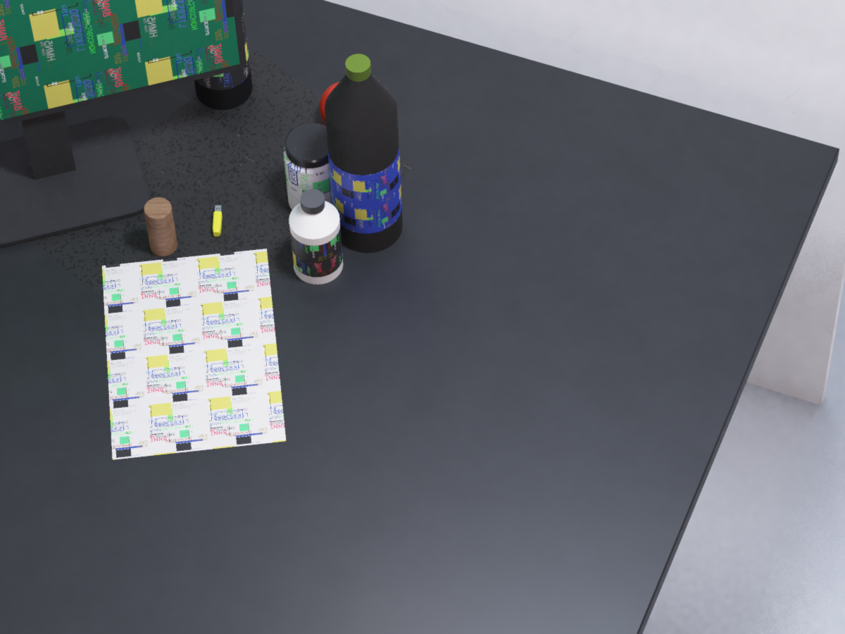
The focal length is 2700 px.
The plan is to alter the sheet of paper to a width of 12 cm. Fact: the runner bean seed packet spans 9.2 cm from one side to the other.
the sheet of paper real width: 21 cm
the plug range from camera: 346 cm
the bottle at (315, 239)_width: 6 cm
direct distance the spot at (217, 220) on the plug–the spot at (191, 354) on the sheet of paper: 20 cm
